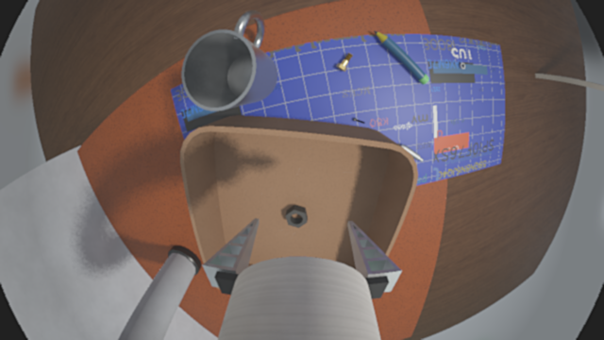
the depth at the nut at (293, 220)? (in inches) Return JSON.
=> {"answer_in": 12.8}
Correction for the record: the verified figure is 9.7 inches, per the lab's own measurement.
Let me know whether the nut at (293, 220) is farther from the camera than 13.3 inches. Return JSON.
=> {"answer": false}
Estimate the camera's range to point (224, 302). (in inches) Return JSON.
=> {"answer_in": 14.3}
